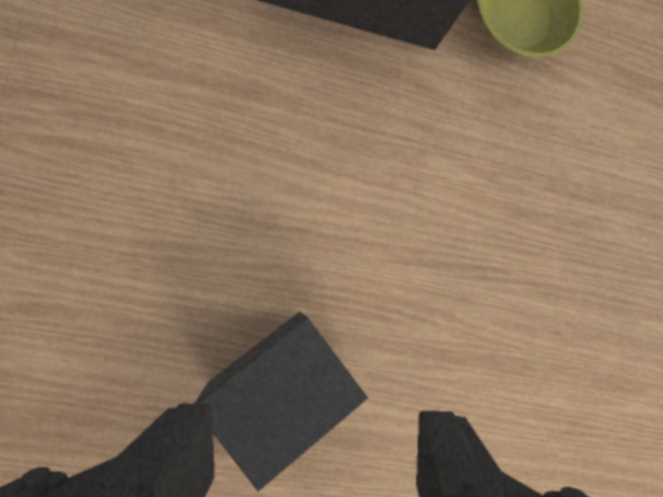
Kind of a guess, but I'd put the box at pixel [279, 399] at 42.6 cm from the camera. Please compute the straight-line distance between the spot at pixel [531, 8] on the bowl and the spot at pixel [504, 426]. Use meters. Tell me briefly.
Roughly 0.277 m.

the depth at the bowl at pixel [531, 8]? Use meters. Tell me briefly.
About 0.281 m.

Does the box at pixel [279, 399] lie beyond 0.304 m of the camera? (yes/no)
no

